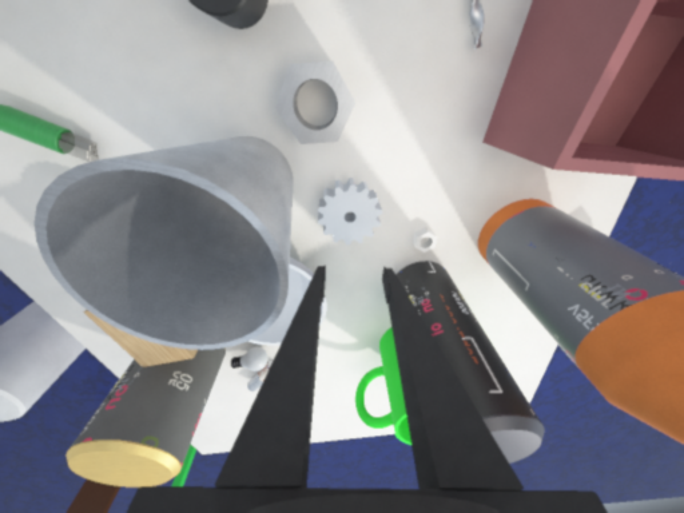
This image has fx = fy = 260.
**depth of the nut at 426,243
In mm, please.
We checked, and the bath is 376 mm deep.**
216 mm

